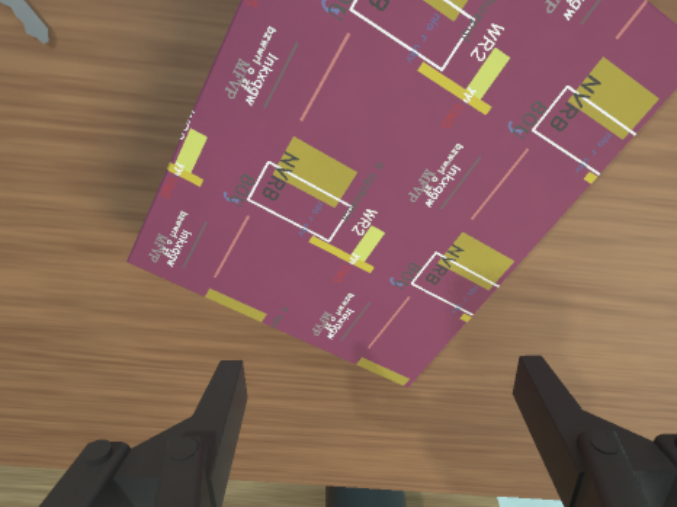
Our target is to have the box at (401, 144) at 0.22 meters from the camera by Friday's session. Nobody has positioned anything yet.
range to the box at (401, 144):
0.18 meters.
